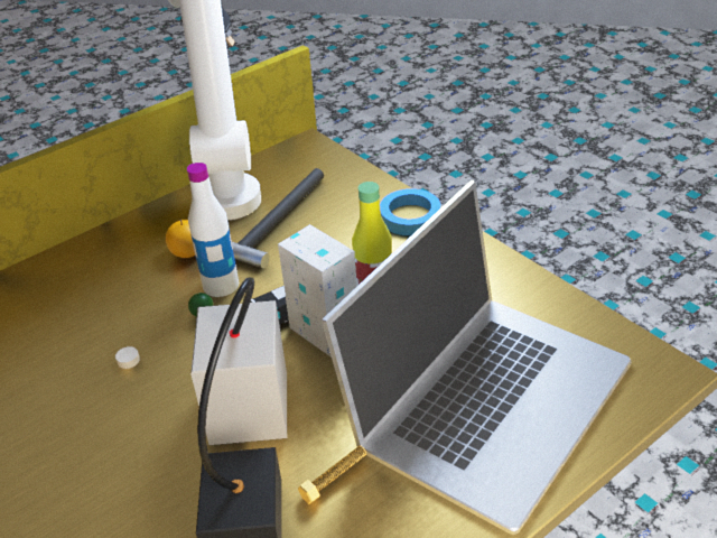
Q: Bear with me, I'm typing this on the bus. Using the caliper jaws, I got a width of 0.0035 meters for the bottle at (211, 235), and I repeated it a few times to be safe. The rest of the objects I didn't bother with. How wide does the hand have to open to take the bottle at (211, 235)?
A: 0.0035 meters can't be right. It looks like about 0.06 meters.
